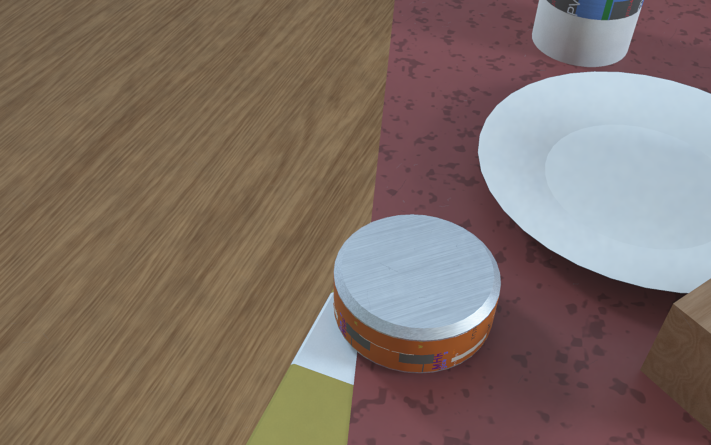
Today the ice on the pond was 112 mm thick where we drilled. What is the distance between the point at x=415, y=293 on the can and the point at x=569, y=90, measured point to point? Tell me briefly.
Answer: Estimated: 240 mm.
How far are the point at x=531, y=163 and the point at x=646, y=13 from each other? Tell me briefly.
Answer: They're about 249 mm apart.
